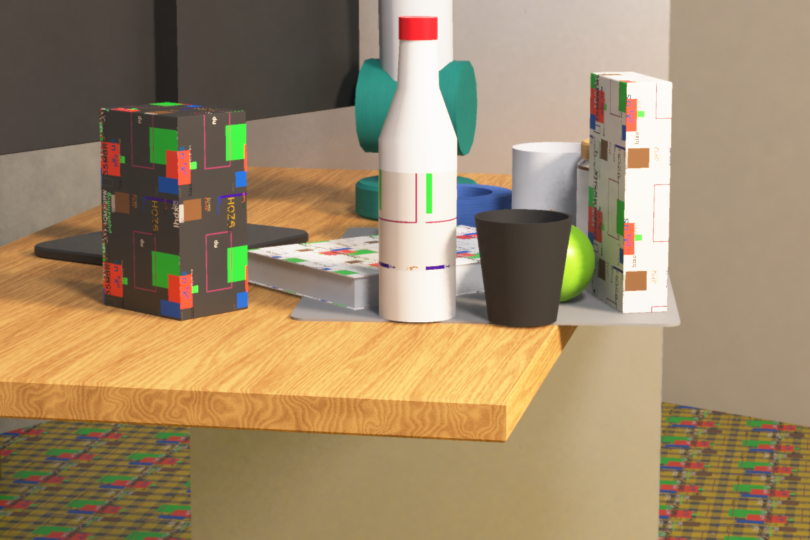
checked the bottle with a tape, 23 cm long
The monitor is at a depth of 192 cm.
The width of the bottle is 6 cm.
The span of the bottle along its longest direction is 23 cm.
